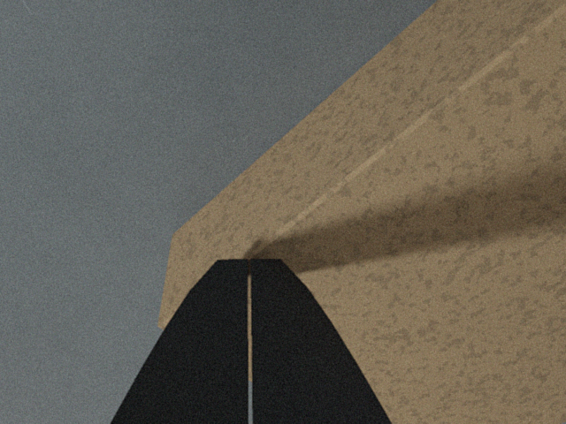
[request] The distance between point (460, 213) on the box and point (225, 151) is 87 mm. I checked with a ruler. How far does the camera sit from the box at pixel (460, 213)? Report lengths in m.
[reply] 0.145 meters
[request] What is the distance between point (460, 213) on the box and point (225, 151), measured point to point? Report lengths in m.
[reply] 0.087 meters
